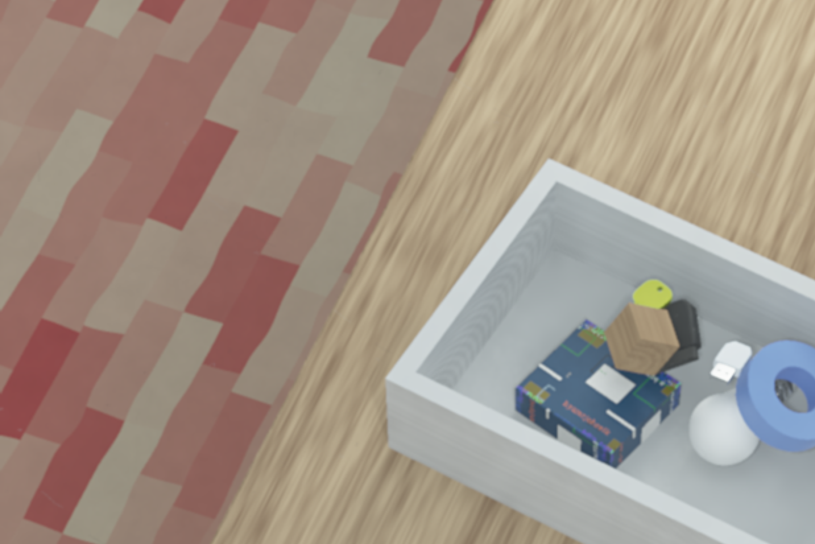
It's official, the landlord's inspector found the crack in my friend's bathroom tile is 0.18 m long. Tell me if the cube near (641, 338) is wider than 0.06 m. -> No.
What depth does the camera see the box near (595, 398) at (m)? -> 2.03
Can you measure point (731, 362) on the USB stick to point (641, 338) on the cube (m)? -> 0.06
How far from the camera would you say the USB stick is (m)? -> 2.01
